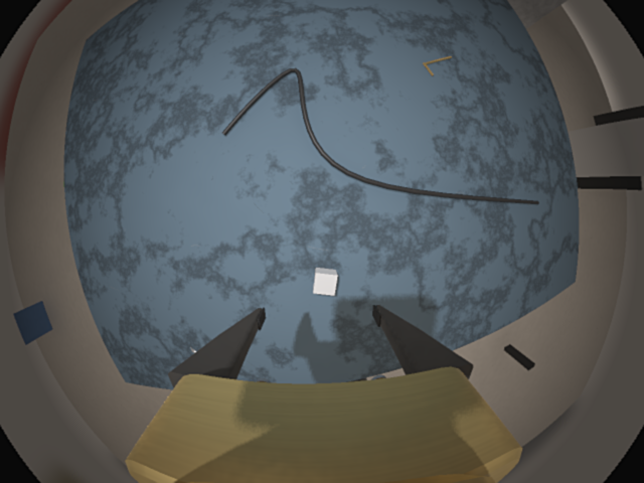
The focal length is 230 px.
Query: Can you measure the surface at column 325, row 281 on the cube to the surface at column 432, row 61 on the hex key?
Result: 32.7 centimeters
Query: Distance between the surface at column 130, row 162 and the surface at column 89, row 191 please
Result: 11.8 centimeters
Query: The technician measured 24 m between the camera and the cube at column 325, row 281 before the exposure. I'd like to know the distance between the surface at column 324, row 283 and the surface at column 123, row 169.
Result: 32.8 centimeters
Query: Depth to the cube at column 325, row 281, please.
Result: 24 m can't be right. It looks like about 24.3 centimeters.
